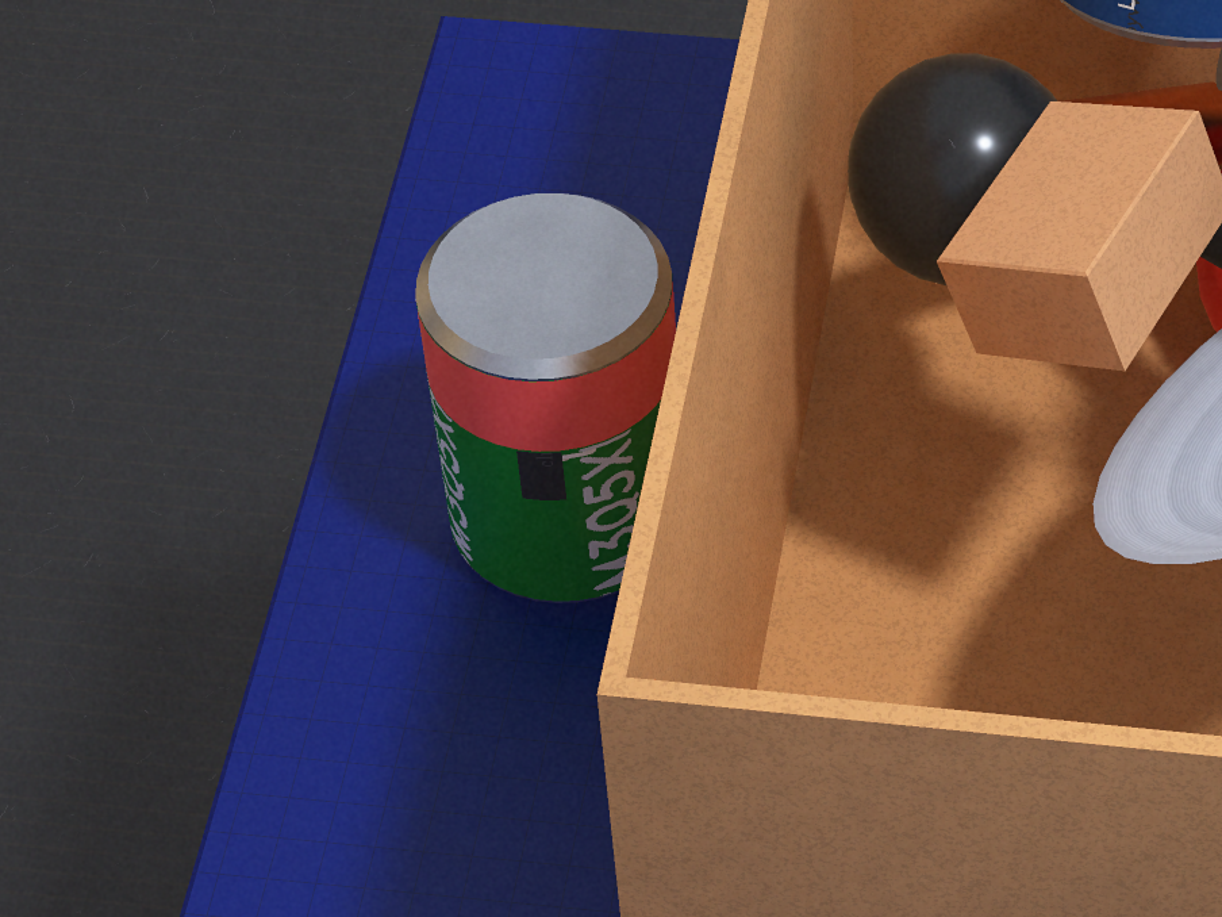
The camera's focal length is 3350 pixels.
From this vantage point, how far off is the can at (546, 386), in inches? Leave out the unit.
37.2
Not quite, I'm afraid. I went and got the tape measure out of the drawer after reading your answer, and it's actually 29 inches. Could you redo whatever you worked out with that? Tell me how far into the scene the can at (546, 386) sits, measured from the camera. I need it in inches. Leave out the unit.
29
